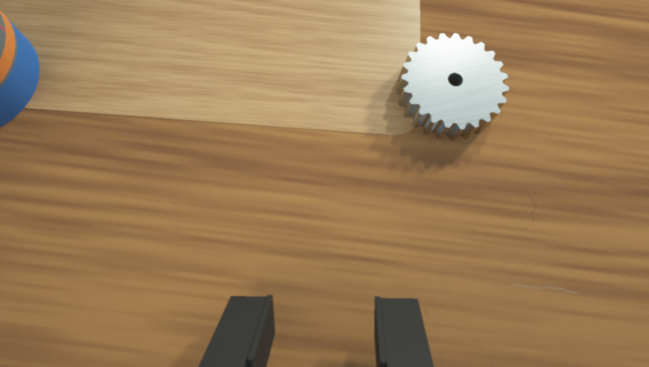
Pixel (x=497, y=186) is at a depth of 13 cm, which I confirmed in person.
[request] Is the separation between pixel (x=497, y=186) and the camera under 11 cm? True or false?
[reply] false
